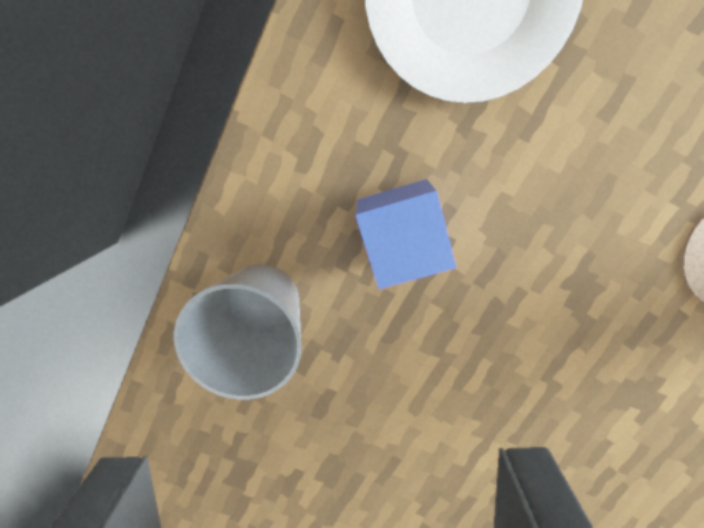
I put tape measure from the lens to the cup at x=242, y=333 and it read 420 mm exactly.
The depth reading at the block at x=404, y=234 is 343 mm.
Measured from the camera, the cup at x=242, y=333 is 420 mm away.
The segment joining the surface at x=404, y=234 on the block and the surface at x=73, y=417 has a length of 1544 mm.
